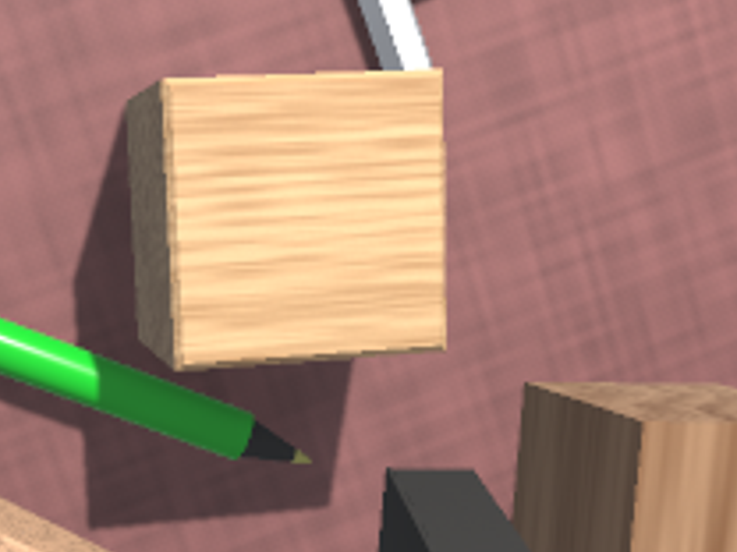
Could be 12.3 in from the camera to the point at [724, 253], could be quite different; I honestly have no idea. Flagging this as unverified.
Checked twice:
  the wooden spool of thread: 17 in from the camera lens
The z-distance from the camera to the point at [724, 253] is 10.6 in.
